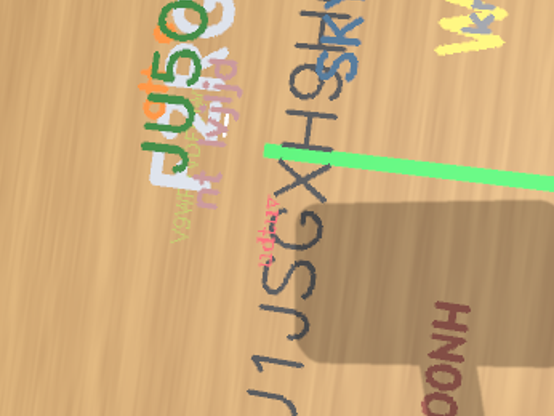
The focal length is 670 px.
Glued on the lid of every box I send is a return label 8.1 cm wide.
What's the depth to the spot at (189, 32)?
Somewhere near 21.3 cm.
